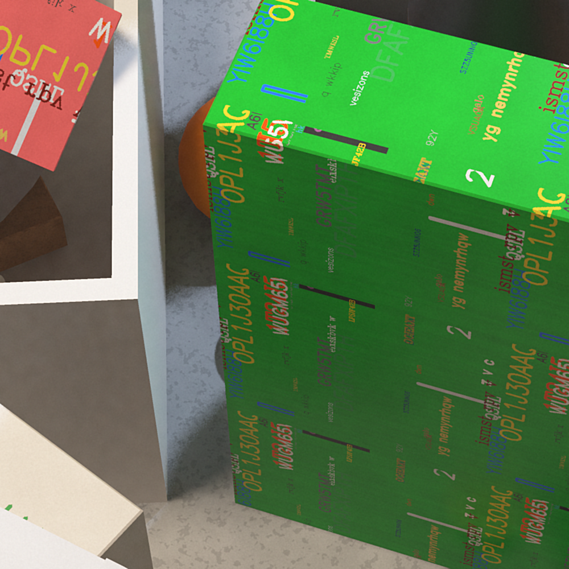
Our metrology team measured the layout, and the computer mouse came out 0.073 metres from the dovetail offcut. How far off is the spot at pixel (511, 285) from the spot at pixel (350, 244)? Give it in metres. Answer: 0.058 m
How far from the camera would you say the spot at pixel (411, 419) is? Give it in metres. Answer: 0.791 m
